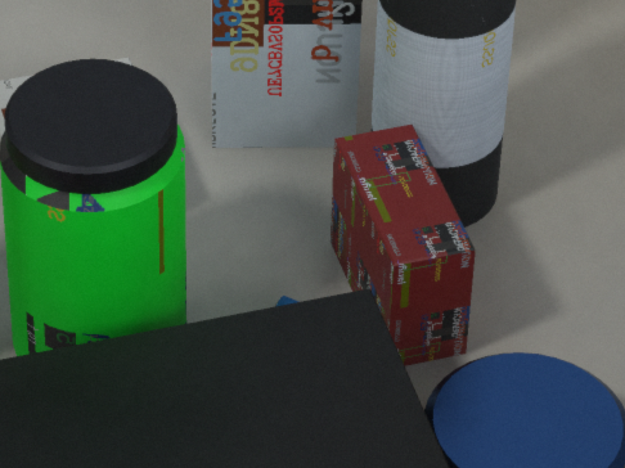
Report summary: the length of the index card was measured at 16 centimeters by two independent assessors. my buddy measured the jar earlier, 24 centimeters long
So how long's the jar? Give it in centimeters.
24 centimeters

